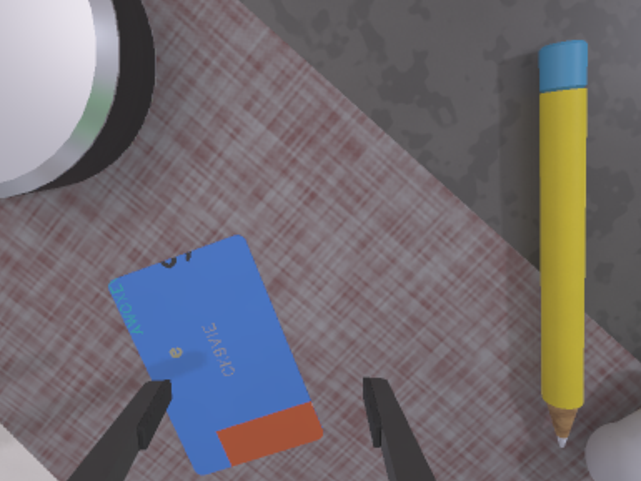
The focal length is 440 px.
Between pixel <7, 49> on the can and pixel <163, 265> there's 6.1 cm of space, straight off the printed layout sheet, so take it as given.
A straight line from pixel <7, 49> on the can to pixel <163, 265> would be 6.1 cm long.
